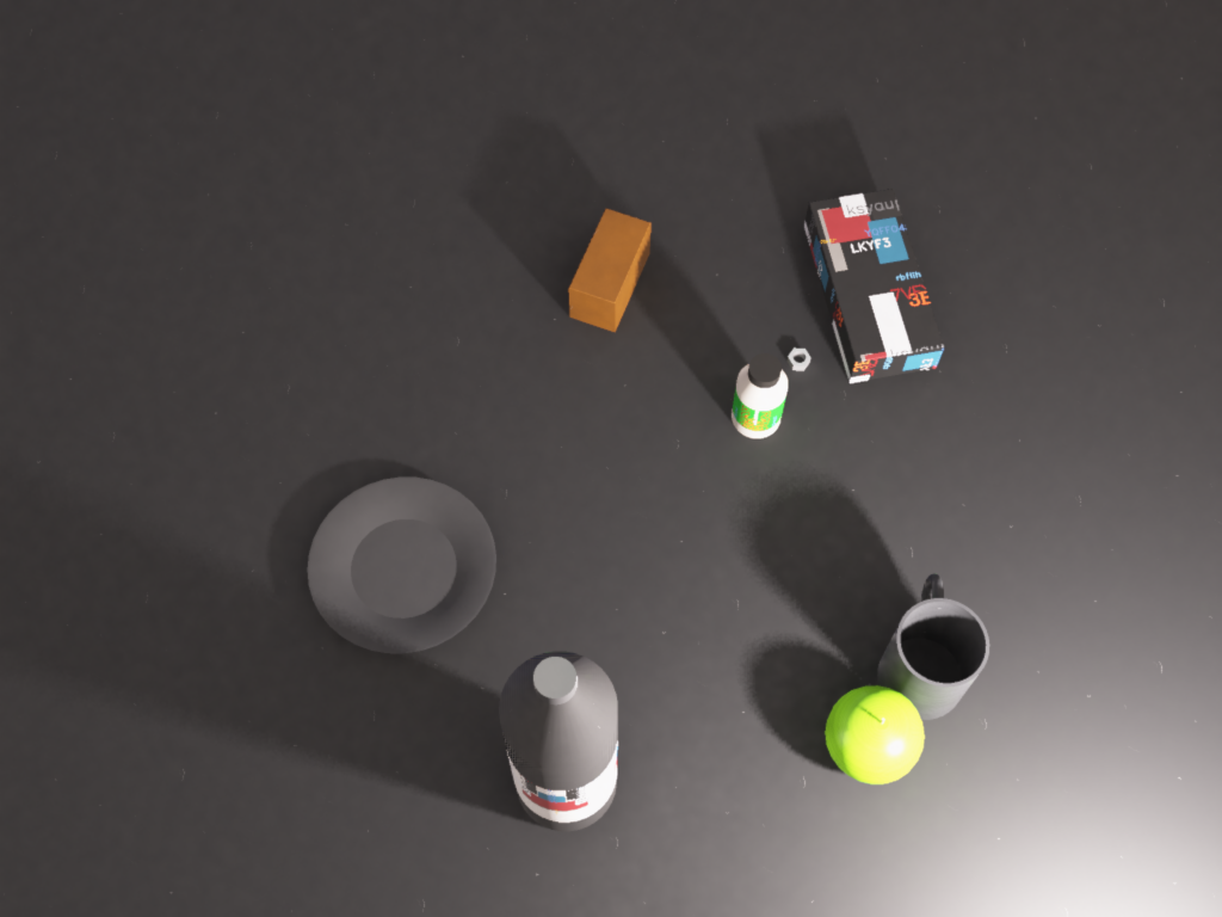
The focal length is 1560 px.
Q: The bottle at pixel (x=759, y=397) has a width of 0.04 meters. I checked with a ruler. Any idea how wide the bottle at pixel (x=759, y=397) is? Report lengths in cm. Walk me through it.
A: Real size = 4.0 cm (given)
Answer: 4.0 cm
